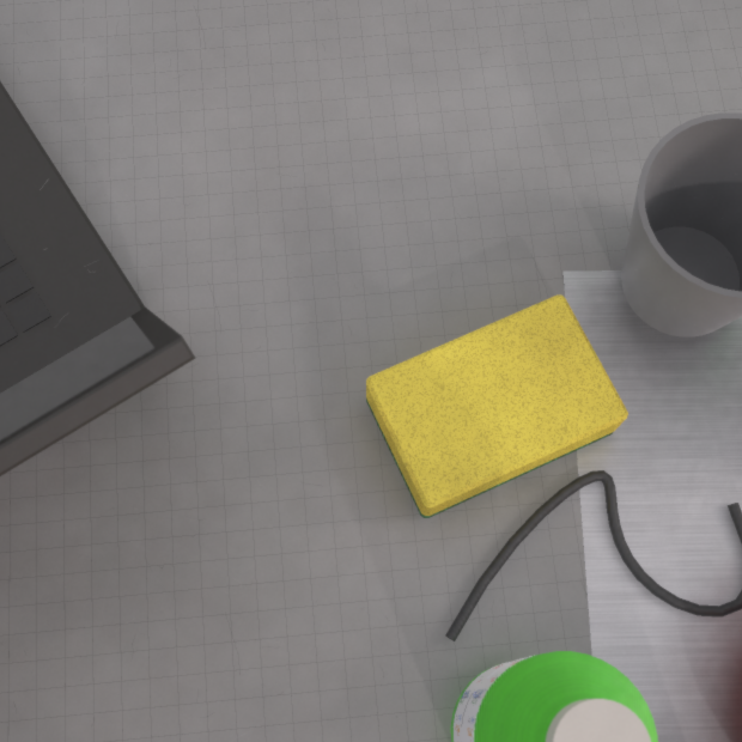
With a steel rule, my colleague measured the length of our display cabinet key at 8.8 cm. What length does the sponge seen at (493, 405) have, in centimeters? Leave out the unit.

11

